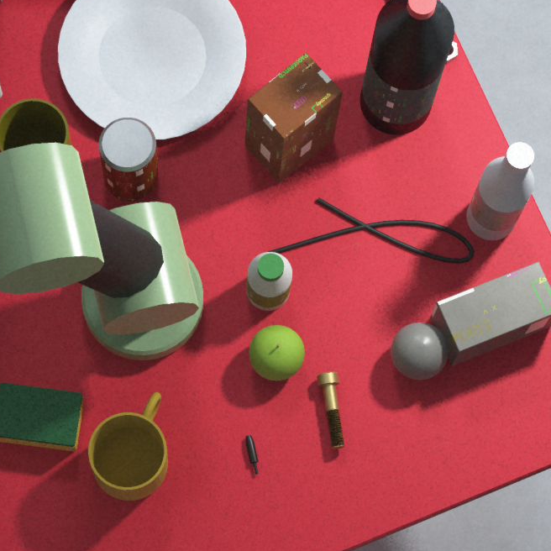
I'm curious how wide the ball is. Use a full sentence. The physical width of the ball comes out to 0.07 m.
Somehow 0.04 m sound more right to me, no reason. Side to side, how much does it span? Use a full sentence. The width of the ball is 0.07 m.
